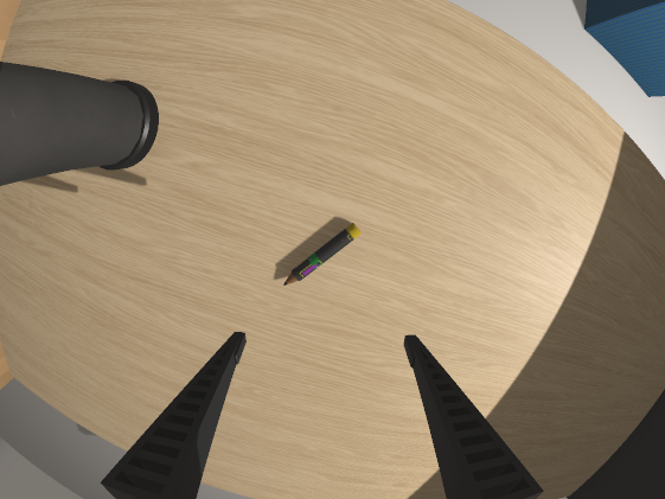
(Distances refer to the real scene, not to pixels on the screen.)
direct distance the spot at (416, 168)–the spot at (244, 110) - 16.1 centimeters
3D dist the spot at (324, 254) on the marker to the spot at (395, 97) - 15.3 centimeters
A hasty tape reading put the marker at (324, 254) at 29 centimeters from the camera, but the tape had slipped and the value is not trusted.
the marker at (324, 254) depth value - 27 centimeters
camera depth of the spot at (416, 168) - 26.1 centimeters
